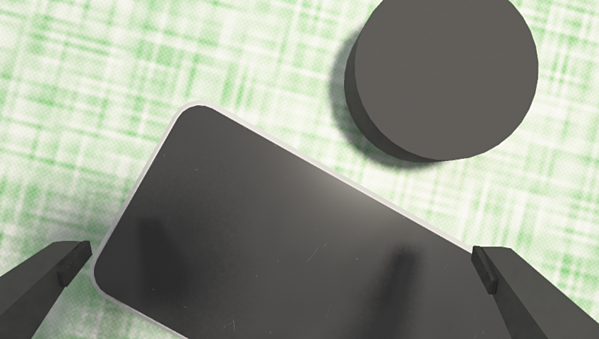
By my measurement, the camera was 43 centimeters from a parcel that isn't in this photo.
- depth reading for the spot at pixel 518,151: 17.7 centimeters
